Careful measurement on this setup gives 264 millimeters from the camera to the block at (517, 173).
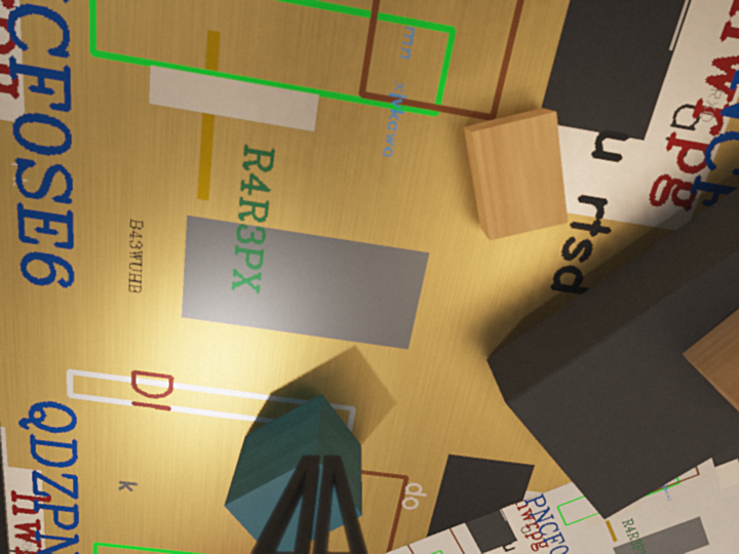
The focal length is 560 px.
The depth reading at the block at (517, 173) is 264 millimeters.
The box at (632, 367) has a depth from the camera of 274 millimeters.
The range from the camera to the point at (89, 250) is 294 millimeters.
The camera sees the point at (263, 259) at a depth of 298 millimeters.
